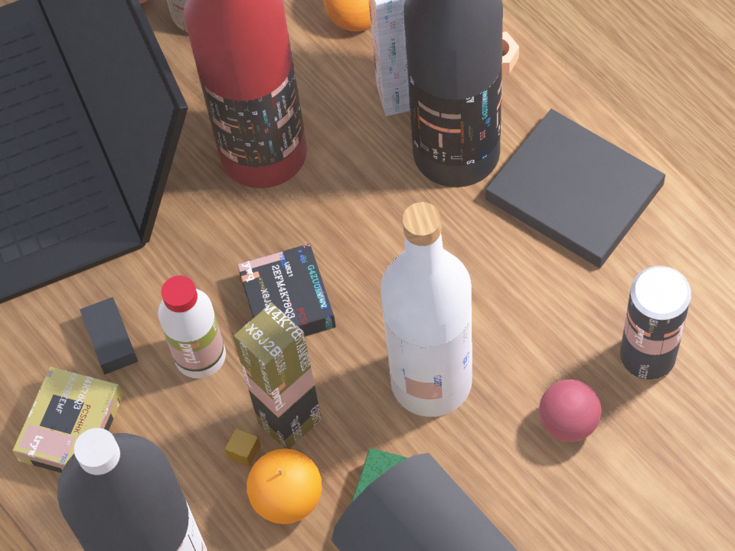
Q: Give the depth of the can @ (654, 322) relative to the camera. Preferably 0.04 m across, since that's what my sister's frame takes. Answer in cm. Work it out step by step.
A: Physical size ≈ 5.2 cm
Edges: (625, 316), (683, 329)
Apparent size = √((683 - 625)² + (329 - 316)²) = 59 px
Focal length ≈ 1710 px
Depth = focal length · physical size / apparent size = 1710 · 5.2 / 59 = 150.7 cm
